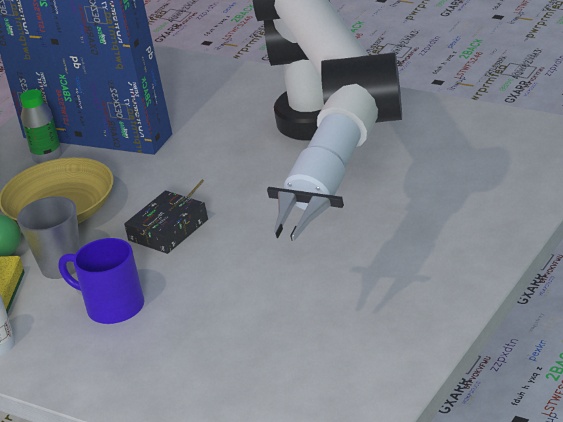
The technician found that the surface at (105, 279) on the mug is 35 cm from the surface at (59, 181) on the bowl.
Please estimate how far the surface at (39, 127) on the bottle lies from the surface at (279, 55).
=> 37 cm
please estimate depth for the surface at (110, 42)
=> 225 cm
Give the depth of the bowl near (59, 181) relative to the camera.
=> 229 cm
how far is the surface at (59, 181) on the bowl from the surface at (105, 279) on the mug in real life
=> 35 cm
